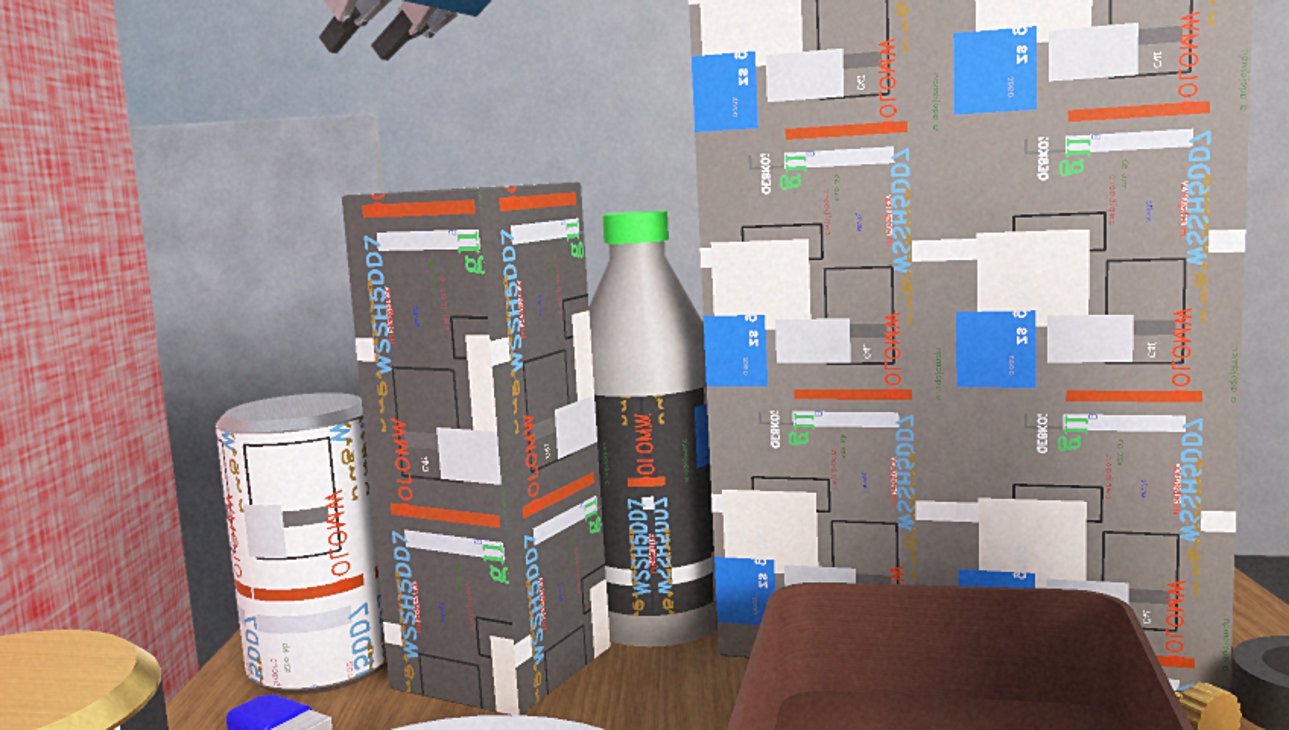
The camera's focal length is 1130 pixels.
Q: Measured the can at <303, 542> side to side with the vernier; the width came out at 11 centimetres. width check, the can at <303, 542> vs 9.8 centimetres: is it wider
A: yep
